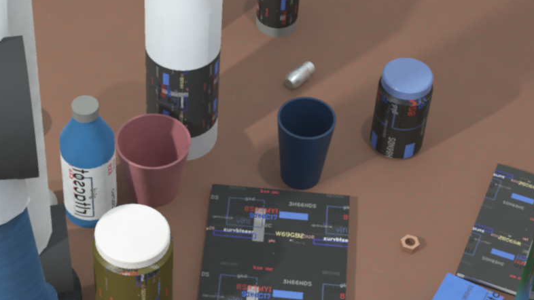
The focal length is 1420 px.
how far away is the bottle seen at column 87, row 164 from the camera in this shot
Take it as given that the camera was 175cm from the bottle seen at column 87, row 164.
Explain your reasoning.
Distance = 175.0 cm (your figure)
There's nothing to calculate: the depth is 175.0 cm.
